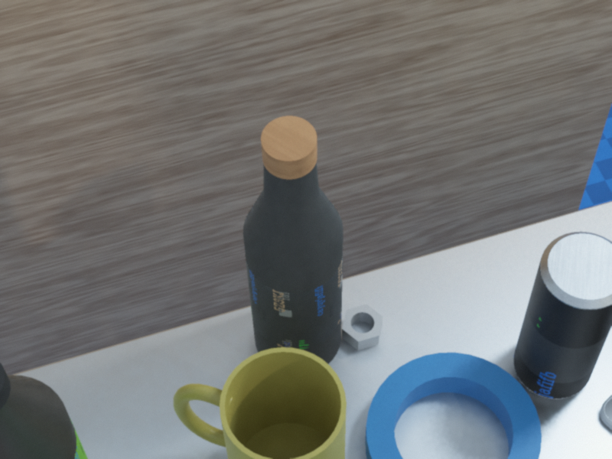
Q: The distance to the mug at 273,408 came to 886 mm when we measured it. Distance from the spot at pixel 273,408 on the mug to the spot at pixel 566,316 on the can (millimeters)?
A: 218 mm
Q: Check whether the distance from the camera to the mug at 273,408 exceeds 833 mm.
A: Yes
